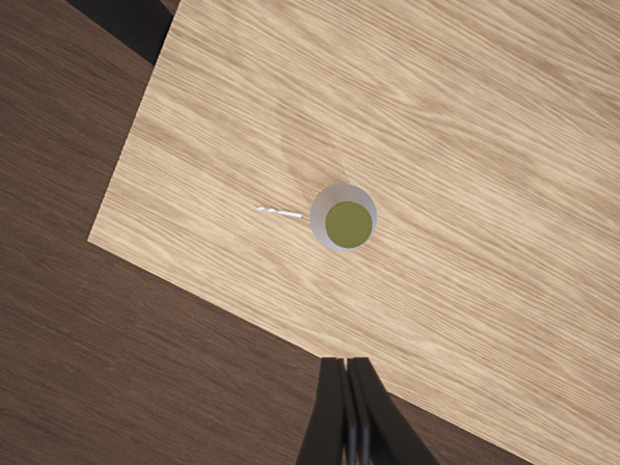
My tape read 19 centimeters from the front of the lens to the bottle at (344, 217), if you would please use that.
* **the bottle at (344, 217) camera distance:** 19 centimeters
